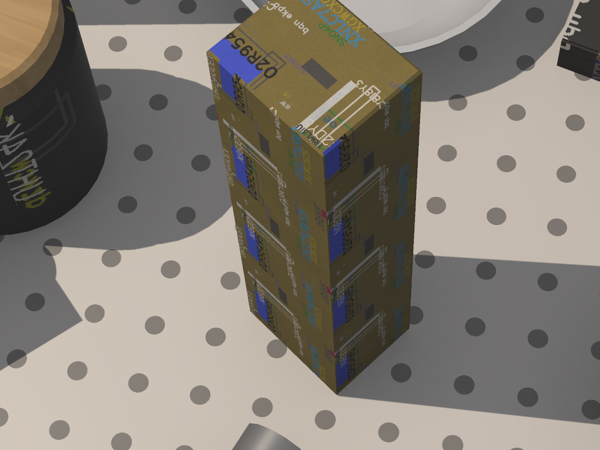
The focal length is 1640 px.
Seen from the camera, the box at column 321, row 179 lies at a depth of 44.4 cm.
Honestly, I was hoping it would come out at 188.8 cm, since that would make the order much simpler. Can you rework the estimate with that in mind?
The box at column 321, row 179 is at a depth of 44.4 cm.
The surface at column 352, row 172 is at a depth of 45.4 cm.
